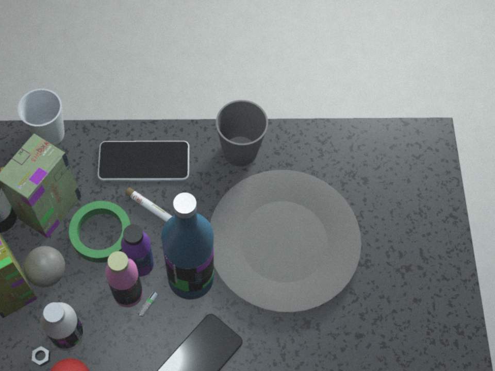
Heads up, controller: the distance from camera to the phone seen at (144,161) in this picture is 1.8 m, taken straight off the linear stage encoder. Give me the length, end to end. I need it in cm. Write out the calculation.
Depth ≈ 180.0 cm (your figure)
Edges: (98, 161), (188, 160)
Apparent size = sqrt((188 - 98)^2 + (161 - 160)^2) = 90 px
Focal length ≈ 790 px
True size = depth * apparent size / focal length = 180.0 * 90 / 790 = 20.5 cm
